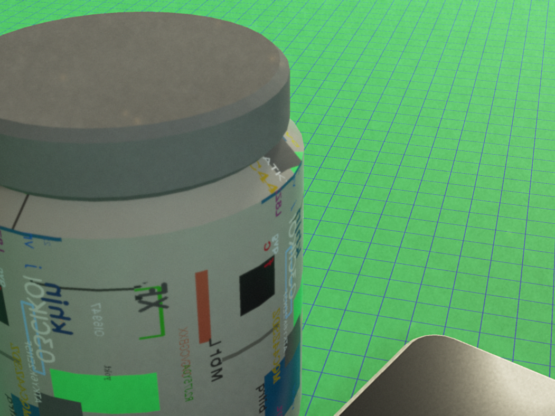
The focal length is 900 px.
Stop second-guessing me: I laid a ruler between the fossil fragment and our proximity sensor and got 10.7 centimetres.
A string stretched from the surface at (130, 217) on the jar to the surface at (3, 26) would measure 38.8 centimetres.
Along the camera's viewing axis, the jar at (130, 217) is 16.7 centimetres out.
